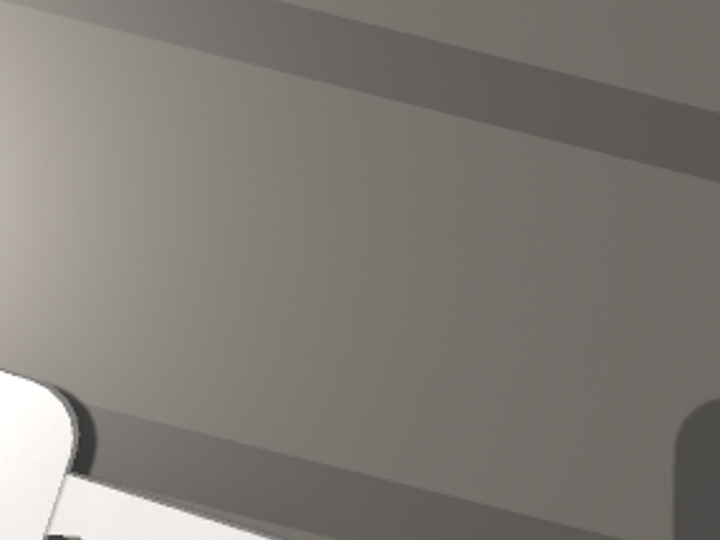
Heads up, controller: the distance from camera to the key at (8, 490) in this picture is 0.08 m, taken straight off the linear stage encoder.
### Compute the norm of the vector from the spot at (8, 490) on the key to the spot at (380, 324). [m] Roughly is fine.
0.03

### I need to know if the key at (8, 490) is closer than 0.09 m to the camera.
Yes

